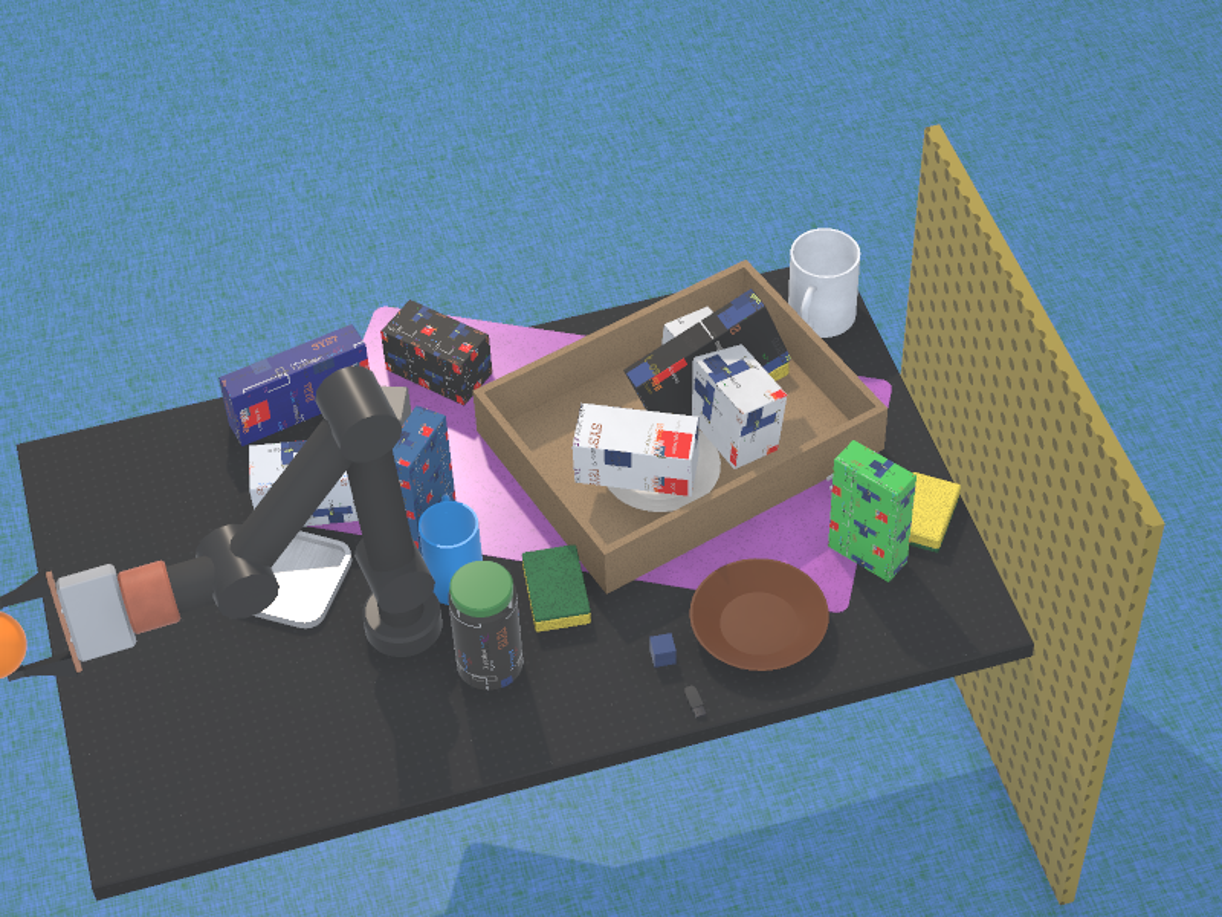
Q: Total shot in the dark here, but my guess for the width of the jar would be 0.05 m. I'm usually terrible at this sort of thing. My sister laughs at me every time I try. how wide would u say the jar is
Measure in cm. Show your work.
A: Distance from the camera ≈ 263.0 cm
Opposite edges: (453, 629), (518, 621)
Size in pixels = √((518 - 453)² + (629 - 621)²) = 65 px
Focal length ≈ 2400 px
Real size = distance from the camera × size in pixels / focal length = 263.0 × 65 / 2400 = 7.1 cm
